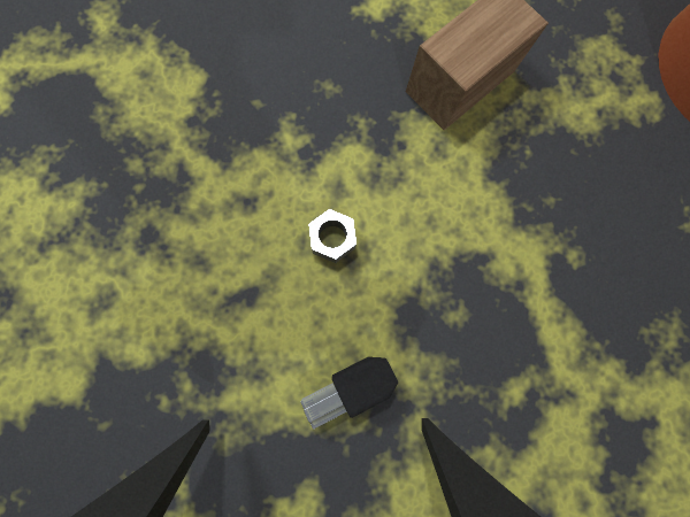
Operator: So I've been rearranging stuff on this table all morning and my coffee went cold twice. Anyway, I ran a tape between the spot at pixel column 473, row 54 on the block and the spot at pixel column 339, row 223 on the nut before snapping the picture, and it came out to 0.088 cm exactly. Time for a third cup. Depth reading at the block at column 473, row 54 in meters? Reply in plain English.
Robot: Around 0.159 m.
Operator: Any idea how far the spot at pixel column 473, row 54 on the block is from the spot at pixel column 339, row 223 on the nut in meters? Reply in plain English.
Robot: That 0.088 cm doesn't fit this picture. I'd estimate 0.088 m.
